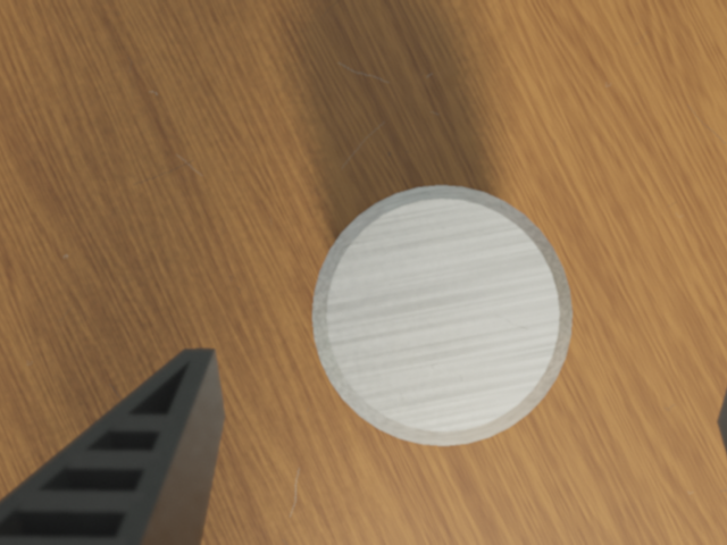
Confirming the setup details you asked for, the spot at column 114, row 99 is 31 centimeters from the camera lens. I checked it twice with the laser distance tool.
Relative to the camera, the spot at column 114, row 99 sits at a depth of 31 centimeters.
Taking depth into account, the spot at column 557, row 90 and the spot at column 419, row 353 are 14.7 centimeters apart.
